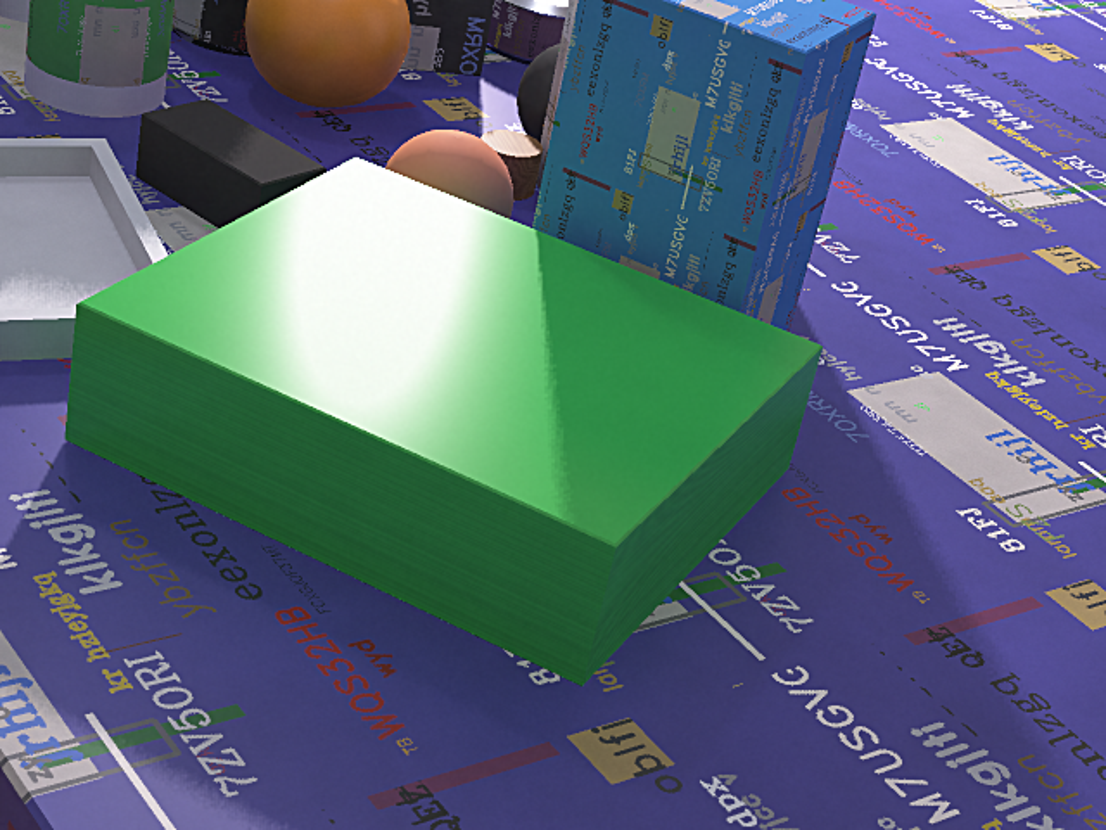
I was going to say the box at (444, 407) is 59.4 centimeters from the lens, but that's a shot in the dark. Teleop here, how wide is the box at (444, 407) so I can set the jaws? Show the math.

Depth: about 77.1 cm
Endpoints: (124, 280), (732, 528)
Apparent span = sqrt((732 - 124)^2 + (528 - 280)^2) = 657 px
Focal length: about 2200 px
Actual span = depth * apparent span / focal length = 77.1 * 657 / 2200 = 23.0 cm
